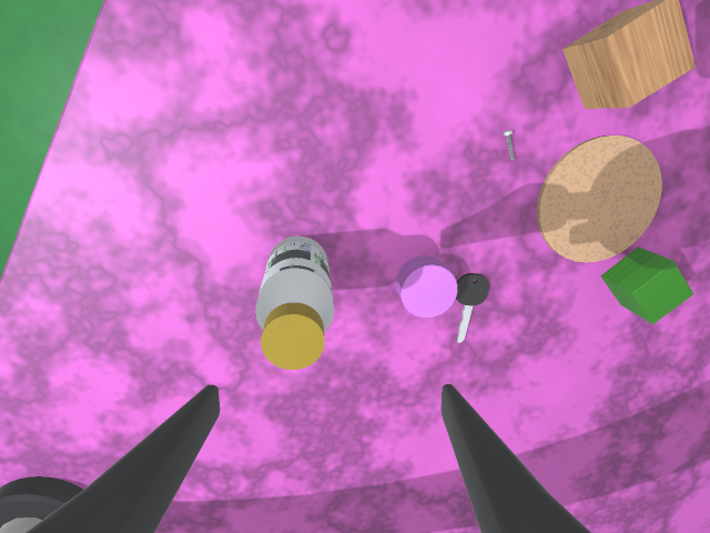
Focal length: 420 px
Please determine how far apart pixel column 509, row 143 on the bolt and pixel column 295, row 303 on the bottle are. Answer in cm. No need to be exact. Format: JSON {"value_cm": 18}
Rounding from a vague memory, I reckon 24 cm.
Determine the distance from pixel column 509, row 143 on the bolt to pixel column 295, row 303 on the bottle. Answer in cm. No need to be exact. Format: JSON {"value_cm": 18}
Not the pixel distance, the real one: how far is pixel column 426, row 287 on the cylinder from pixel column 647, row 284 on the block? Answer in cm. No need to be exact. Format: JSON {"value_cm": 16}
